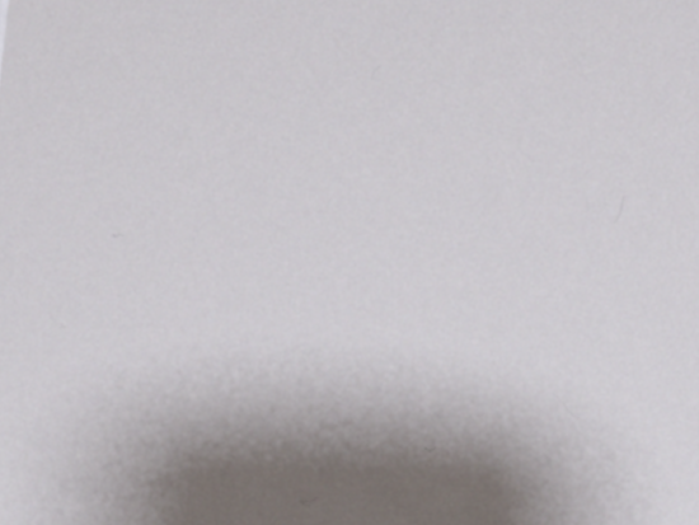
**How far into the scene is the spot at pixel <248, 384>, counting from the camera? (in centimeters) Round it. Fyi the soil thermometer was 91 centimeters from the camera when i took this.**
107

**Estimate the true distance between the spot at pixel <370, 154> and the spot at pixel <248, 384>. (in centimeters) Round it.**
14

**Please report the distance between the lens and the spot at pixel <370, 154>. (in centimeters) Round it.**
118

